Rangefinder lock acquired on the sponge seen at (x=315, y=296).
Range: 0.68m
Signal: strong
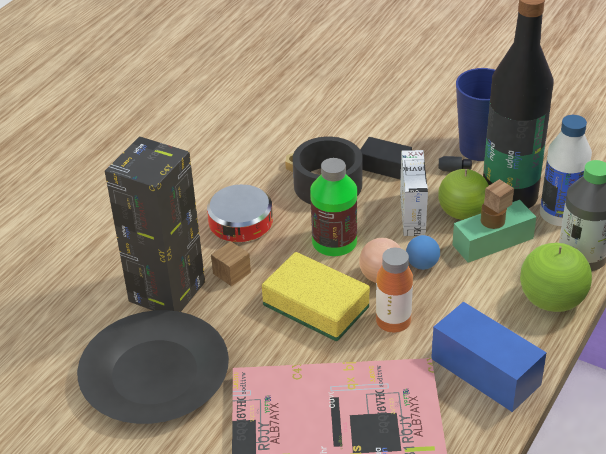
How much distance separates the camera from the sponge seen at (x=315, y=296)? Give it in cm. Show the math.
Distance = 68.0 cm, as given
So the depth is 68.0 cm.
